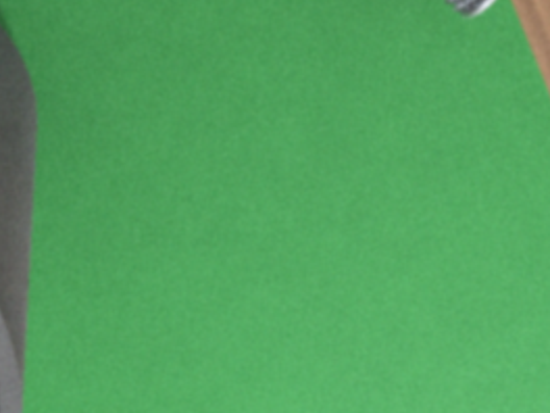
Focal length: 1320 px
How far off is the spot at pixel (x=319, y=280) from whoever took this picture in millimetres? About 282 millimetres
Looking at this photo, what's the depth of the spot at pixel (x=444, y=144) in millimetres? About 269 millimetres
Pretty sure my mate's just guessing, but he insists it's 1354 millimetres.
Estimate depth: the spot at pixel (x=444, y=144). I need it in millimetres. About 269 millimetres
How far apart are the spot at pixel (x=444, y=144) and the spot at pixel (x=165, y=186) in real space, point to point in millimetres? About 58 millimetres
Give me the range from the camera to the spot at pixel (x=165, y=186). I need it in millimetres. About 272 millimetres
